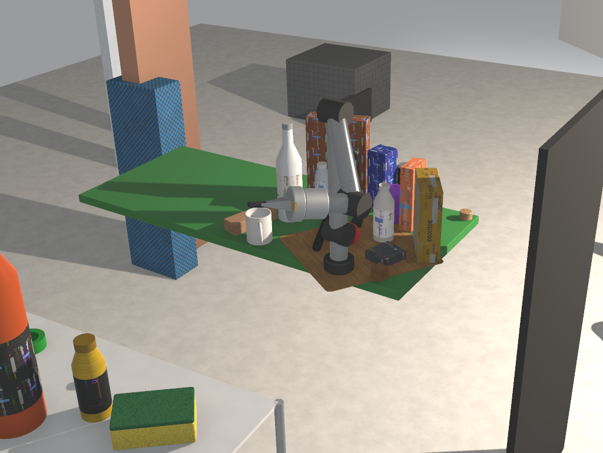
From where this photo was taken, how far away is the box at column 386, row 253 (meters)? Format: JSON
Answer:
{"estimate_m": 2.19}
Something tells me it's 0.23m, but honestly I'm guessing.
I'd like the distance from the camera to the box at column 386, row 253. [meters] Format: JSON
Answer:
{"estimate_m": 2.19}
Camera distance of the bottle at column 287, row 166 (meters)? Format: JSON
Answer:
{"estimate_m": 2.36}
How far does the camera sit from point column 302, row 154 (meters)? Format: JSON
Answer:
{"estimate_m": 4.95}
